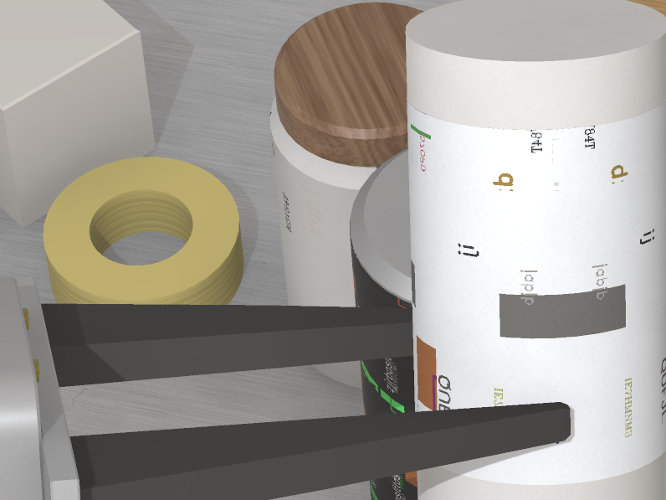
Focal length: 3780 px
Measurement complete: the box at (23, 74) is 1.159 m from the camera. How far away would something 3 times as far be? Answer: 3.477 m
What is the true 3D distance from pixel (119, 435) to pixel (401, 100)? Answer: about 0.273 m
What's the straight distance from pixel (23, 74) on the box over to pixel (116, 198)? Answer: about 0.048 m
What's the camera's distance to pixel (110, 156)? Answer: about 1.195 m
